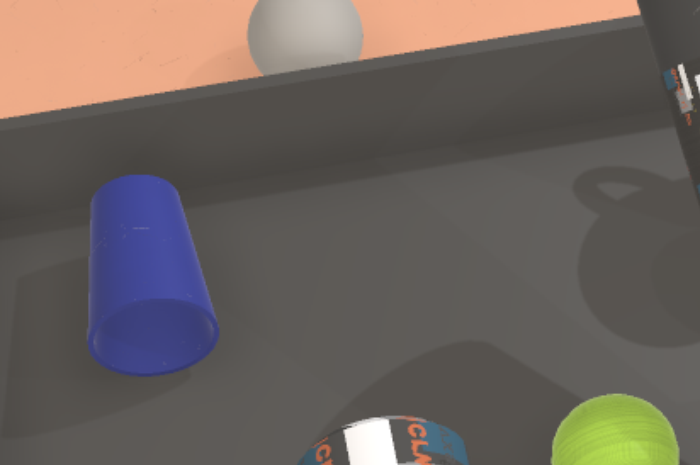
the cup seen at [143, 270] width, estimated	6 centimetres
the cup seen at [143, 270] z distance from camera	117 centimetres
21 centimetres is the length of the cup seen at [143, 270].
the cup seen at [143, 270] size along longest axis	21 centimetres
